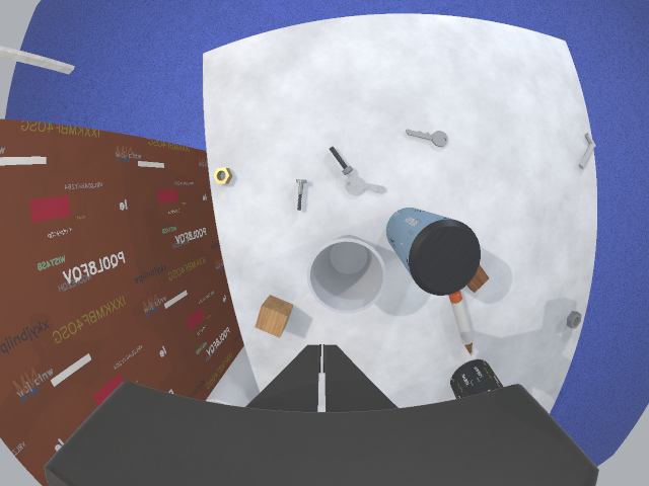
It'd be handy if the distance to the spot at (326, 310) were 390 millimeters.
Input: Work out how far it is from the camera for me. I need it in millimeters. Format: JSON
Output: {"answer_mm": 317}
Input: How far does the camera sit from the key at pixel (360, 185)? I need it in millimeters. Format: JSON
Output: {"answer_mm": 280}
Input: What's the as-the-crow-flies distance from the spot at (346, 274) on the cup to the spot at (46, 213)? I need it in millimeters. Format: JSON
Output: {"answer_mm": 535}
